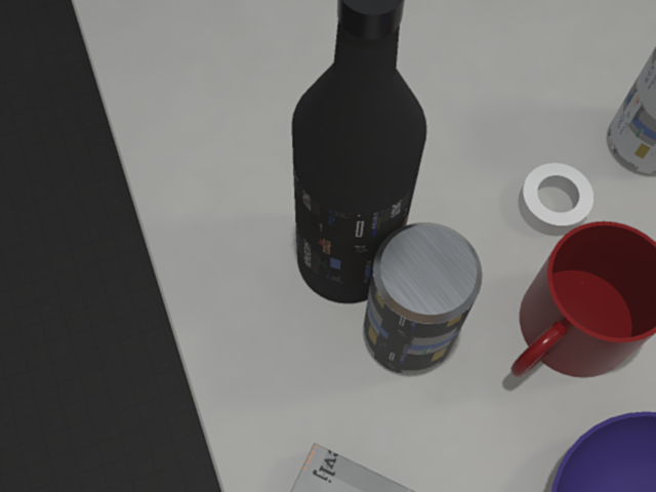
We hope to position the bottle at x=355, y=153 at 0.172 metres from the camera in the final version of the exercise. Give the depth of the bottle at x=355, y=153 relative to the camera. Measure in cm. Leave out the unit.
45.3
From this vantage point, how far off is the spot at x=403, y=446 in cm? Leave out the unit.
59.7
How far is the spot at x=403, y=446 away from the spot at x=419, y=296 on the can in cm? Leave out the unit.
13.8
